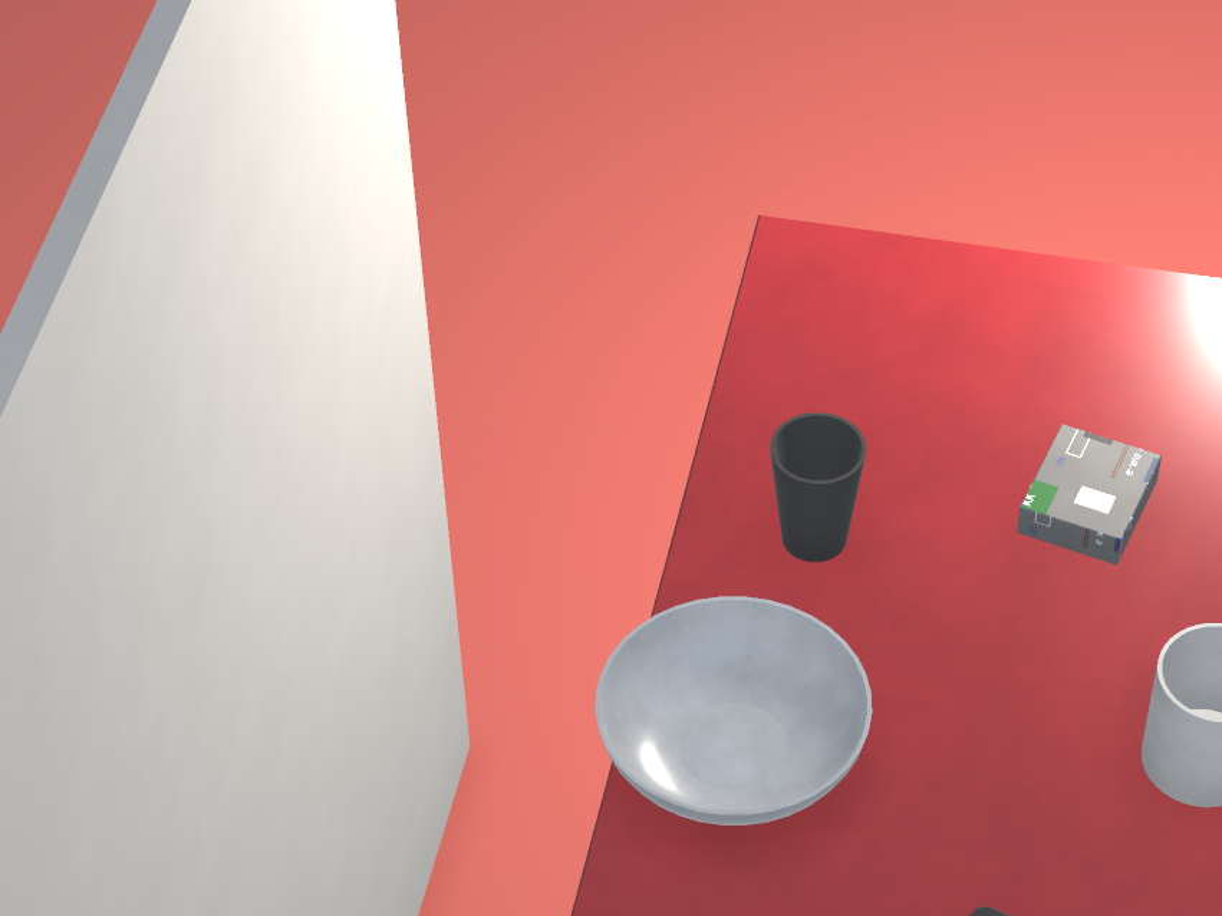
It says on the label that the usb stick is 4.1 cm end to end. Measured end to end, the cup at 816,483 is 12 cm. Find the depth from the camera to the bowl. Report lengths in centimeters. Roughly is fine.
239
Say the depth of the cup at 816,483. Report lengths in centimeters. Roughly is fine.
240
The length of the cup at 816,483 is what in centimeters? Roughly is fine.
12
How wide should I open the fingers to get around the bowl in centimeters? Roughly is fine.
21
